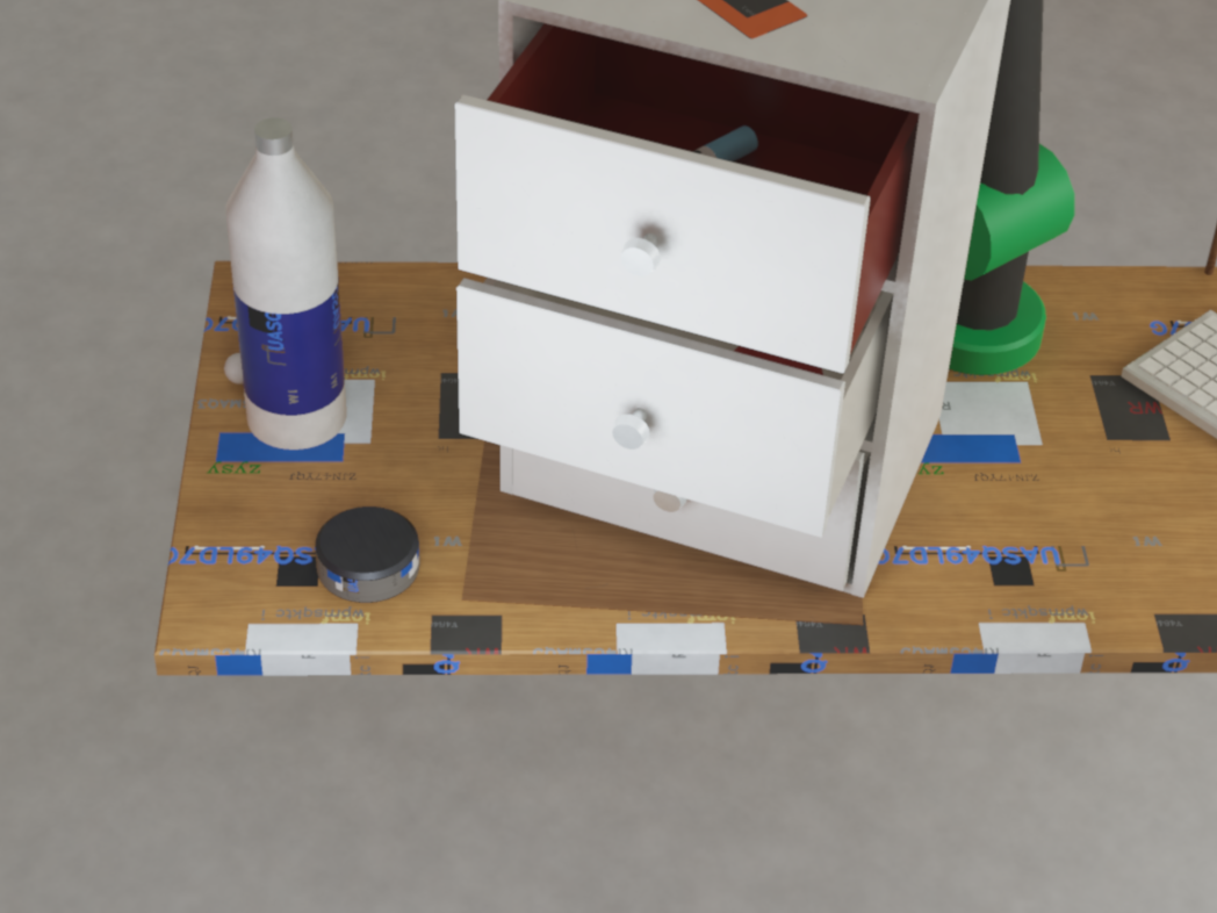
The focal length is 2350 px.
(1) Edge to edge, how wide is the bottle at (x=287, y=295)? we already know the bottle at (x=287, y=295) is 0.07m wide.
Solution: 0.07m
